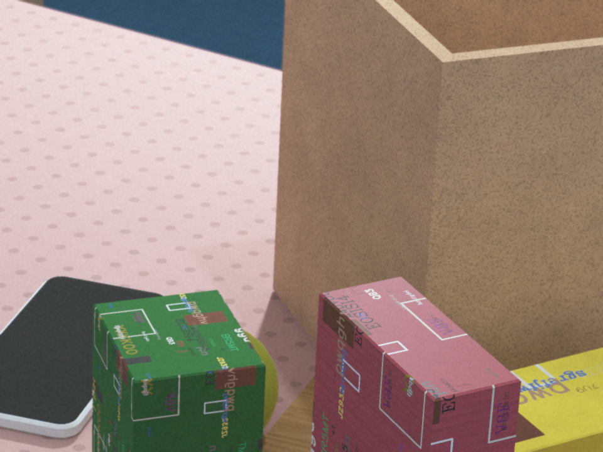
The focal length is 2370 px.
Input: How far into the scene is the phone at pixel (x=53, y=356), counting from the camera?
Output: 125.2 centimeters
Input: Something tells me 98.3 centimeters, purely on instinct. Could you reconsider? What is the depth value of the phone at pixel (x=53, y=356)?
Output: 125.2 centimeters
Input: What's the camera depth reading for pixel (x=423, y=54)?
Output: 110.2 centimeters
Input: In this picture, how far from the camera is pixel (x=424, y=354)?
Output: 89 centimeters
